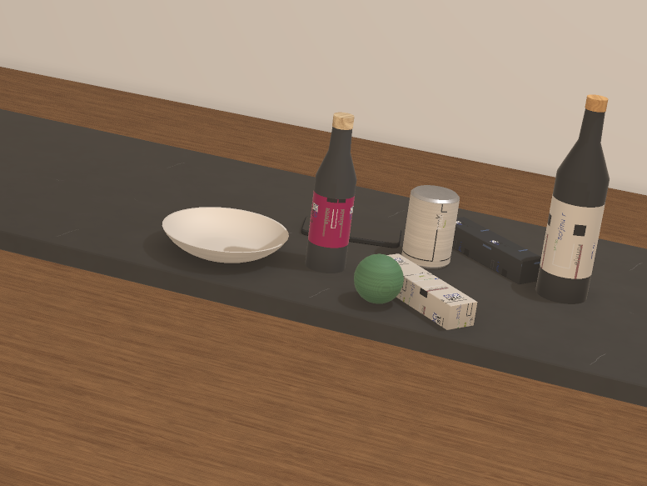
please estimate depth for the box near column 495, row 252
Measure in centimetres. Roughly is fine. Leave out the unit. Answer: 227
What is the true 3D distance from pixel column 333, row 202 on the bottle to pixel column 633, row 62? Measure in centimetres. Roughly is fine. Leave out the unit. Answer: 363
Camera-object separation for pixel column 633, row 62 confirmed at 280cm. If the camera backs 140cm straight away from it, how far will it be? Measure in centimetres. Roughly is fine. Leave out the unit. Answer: 420
